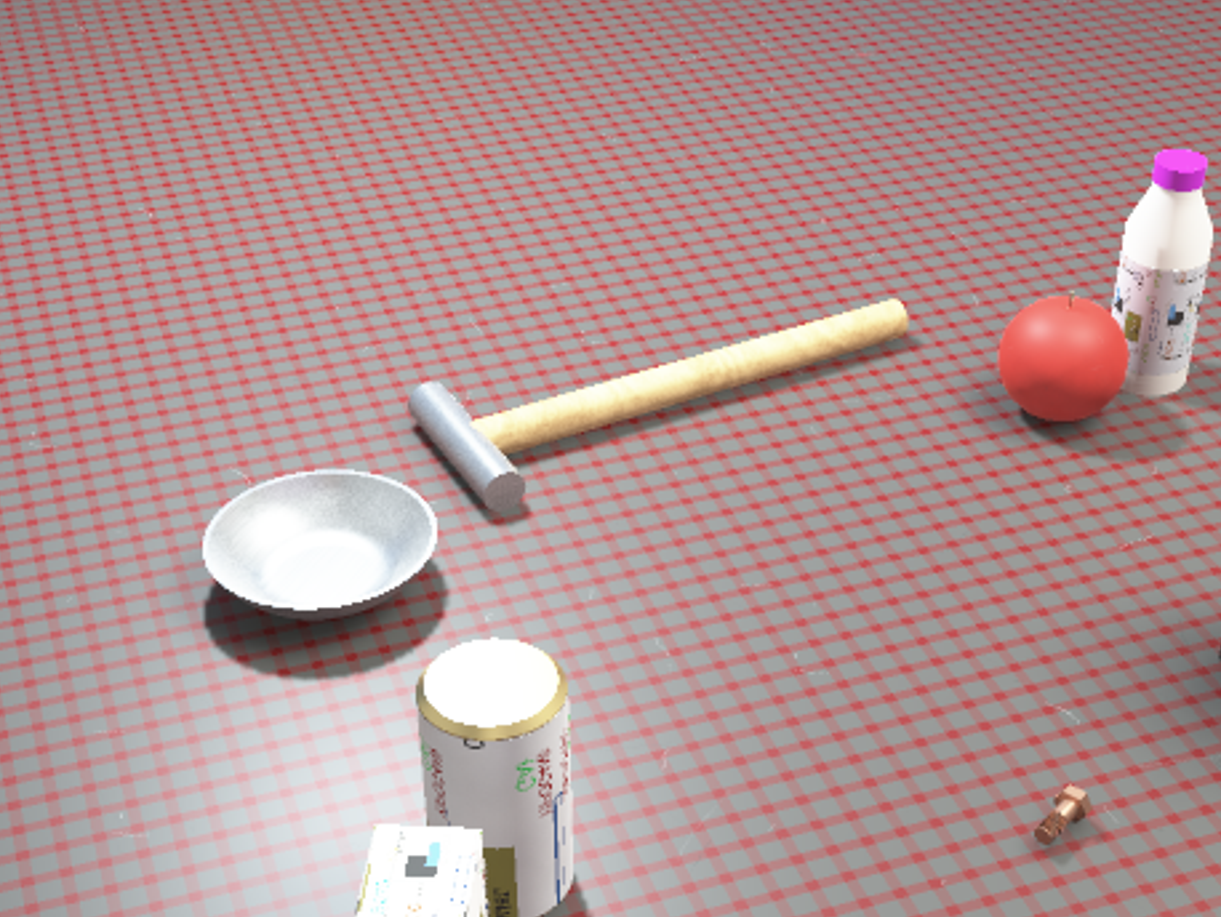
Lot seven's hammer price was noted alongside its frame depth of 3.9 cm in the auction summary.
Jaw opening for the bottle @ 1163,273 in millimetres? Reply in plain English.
The bottle @ 1163,273 measures 49mm across.
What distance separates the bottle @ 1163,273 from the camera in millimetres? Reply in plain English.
The depth of the bottle @ 1163,273 is 1244mm.
